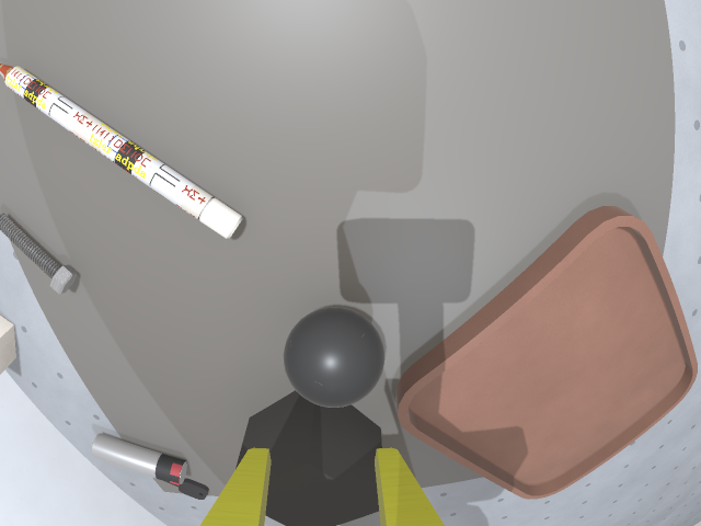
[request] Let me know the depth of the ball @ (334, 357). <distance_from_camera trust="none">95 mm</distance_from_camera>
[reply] Looks like 129 mm.
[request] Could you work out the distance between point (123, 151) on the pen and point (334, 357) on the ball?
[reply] Estimated: 108 mm.
